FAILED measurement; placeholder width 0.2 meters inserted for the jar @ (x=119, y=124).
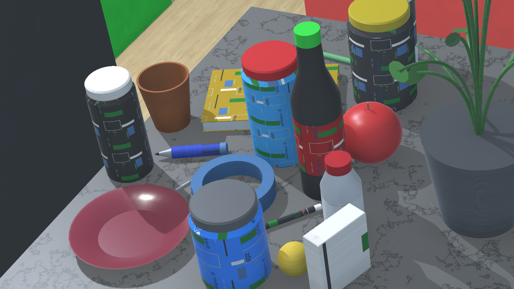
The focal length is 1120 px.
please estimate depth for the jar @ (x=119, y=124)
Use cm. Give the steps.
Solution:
True span ~ 6.2 cm
Edge pixels: (94, 130), (143, 118)
Span in pixels = sqrt((143 - 94)**2 + (130 - 118)**2) = 50 px
Distance = focal length * true span / span in pixels = 1120 * 6.2 / 50 = 138.9 cm
